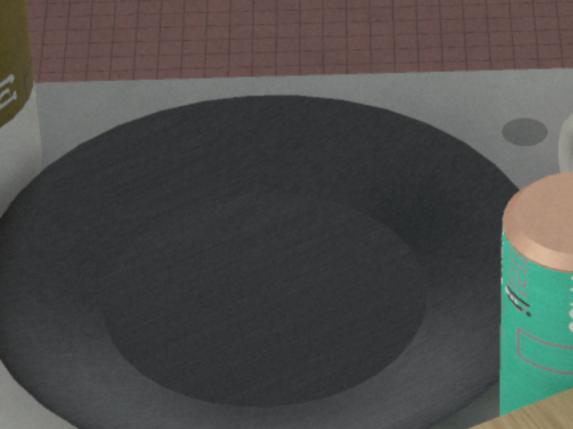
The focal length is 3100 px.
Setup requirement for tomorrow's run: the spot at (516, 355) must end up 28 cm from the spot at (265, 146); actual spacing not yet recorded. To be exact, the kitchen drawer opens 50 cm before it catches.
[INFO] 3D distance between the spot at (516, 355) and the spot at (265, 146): 24.1 cm
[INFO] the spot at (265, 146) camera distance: 130 cm
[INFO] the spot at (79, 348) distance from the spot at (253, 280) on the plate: 8.1 cm
